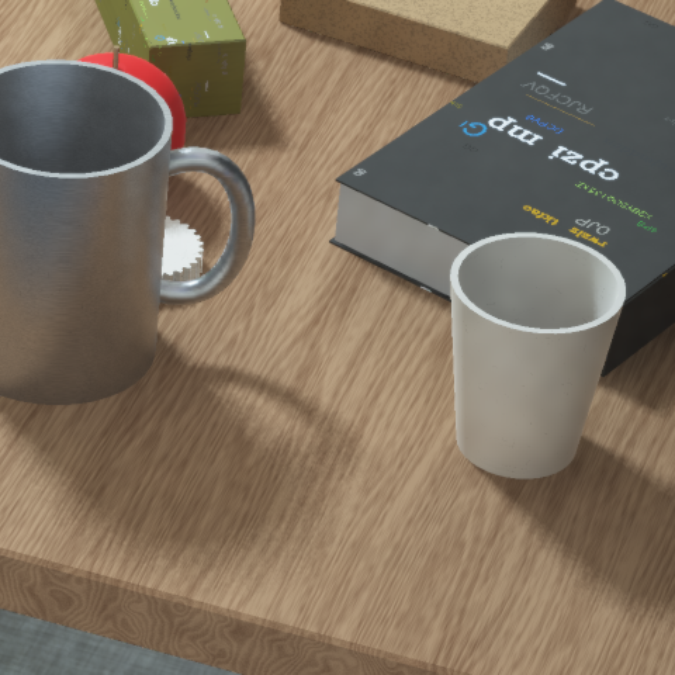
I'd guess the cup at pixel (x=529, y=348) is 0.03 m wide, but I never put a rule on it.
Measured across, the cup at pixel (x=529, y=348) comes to 0.06 m.
